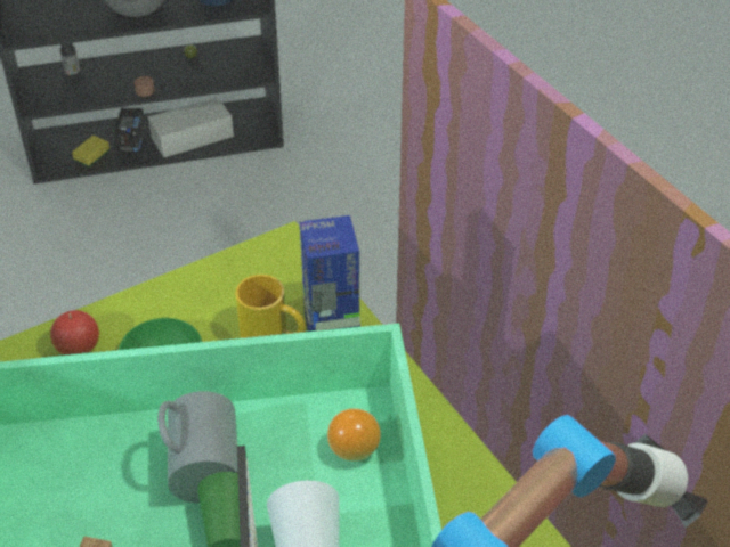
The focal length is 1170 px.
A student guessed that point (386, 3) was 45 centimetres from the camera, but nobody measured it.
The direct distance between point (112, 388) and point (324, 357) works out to 29.2 centimetres.
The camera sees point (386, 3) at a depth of 408.4 centimetres.
